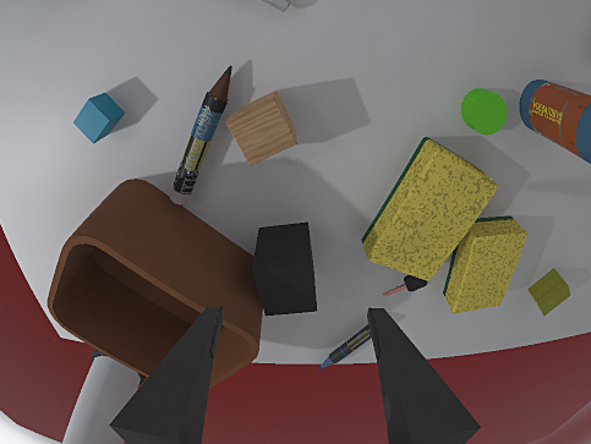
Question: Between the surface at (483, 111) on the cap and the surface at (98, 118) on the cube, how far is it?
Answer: 29 cm

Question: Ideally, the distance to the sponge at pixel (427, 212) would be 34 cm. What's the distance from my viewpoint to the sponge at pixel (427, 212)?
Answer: 23.6 cm

